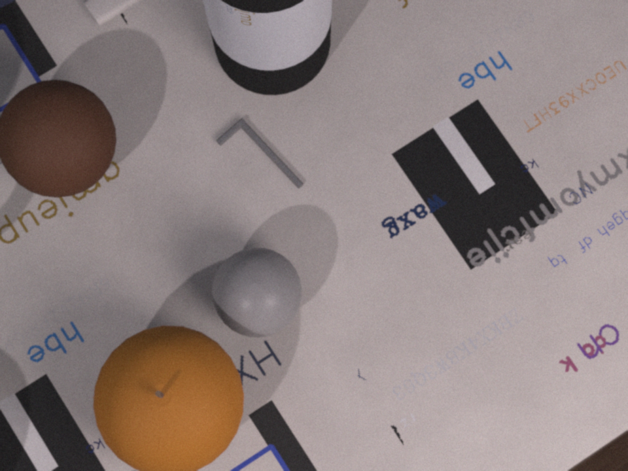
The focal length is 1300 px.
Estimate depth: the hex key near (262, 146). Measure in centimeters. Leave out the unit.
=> 65.2
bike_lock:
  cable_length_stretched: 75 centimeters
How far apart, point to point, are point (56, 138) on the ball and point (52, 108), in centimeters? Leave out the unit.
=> 1.4
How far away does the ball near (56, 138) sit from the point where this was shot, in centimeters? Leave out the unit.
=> 59.9
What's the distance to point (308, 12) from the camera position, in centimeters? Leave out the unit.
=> 56.6
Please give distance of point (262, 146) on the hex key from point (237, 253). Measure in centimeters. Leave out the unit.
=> 6.6
